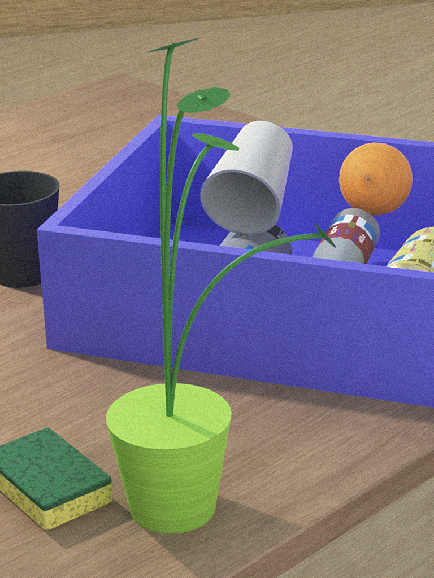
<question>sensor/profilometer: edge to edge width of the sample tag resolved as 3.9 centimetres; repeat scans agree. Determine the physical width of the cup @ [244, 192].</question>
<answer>7 centimetres</answer>
